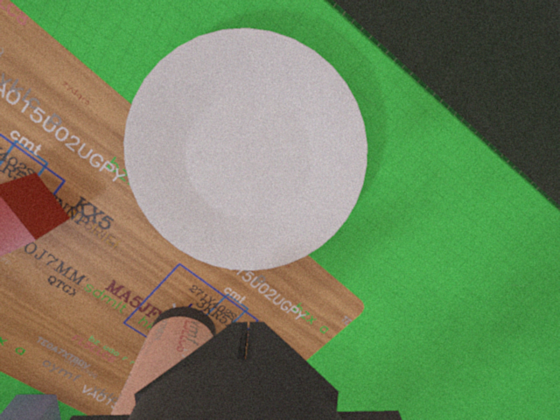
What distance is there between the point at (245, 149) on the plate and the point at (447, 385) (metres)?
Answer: Straight-line distance, the point at (245, 149) on the plate to the point at (447, 385): 0.344 meters.
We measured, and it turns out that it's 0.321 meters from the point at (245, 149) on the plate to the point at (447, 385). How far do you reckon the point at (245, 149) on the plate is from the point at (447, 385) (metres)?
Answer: The straight-line distance between the point at (245, 149) on the plate and the point at (447, 385) is 0.321 meters.
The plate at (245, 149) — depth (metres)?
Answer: The plate at (245, 149) has a depth from the camera of 0.224 meters.
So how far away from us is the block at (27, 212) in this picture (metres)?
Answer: The range from the camera to the block at (27, 212) is 0.201 meters.
